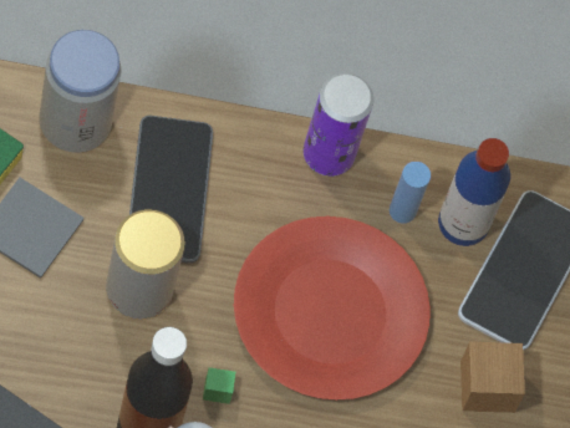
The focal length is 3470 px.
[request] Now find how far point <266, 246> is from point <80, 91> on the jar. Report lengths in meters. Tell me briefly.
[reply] About 0.25 m.
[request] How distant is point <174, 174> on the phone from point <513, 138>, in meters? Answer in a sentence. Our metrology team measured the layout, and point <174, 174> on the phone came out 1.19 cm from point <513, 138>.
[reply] Roughly 1.19 m. The 1.19 cm figure must have the wrong number or unit.
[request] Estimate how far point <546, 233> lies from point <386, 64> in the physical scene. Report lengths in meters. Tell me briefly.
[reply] roughly 1.14 m
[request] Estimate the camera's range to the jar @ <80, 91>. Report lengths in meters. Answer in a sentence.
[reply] The depth is 3.31 m.
